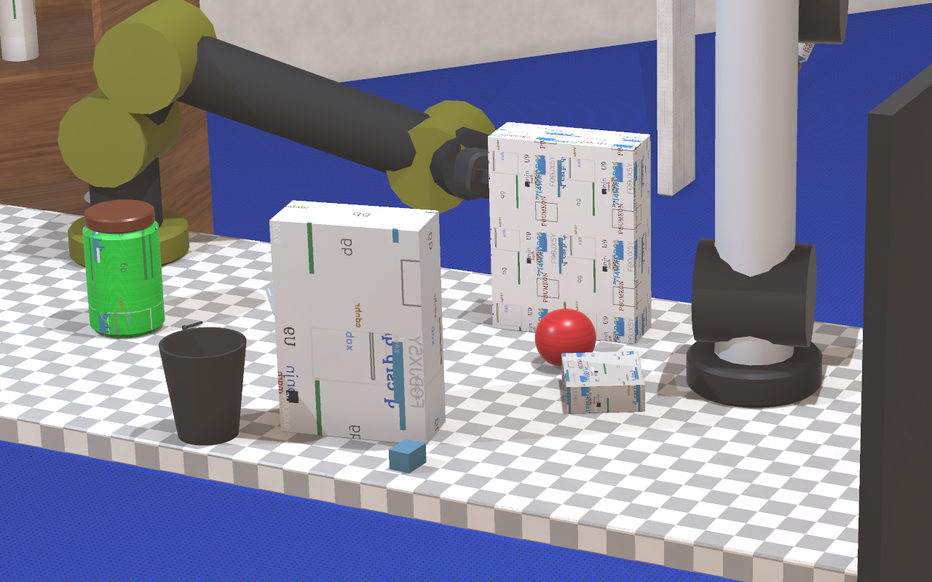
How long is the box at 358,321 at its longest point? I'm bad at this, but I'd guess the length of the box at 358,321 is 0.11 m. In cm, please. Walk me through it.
Distance ≈ 260.4 cm
Opposite edges: (353, 205), (361, 439)
Size in the image = √((361 − 353)² + (439 − 205)²) = 234 px
Focal length ≈ 2730 px
Real size = distance × size in the image / focal length = 260.4 × 234 / 2730 = 22.3 cm
